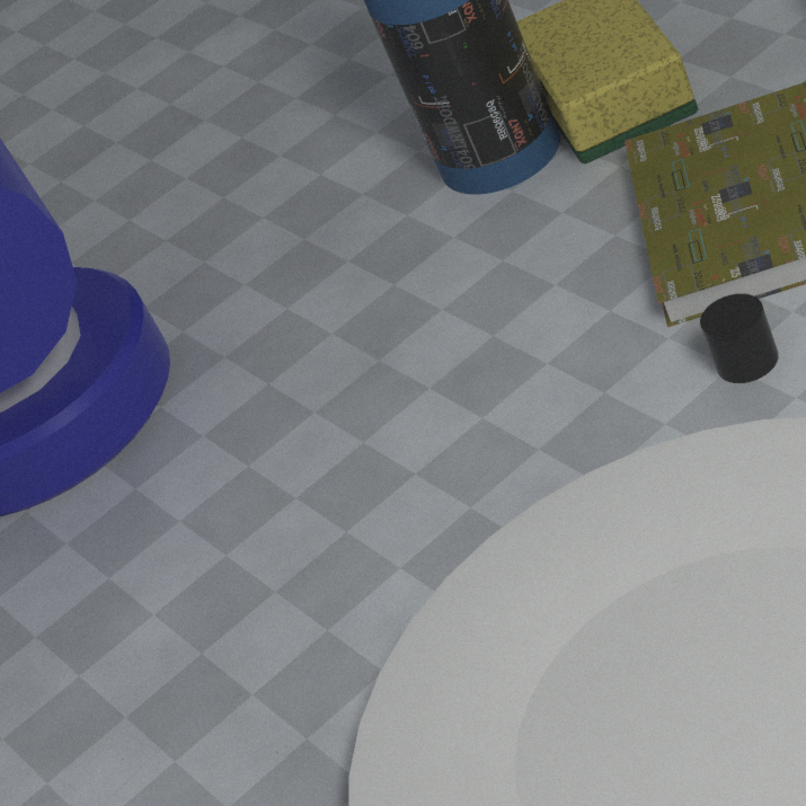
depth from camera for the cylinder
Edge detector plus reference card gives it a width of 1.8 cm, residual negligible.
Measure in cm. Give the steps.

Real span ~ 1.8 cm (given)
Edge pixels: (709, 348), (769, 328)
Span in pixels = sqrt((769 - 709)**2 + (348 - 328)**2) = 63 px
Focal length ~ 2090 px
Distance = focal length * real span / span in pixels = 2090 * 1.8 / 63 = 59.7 cm
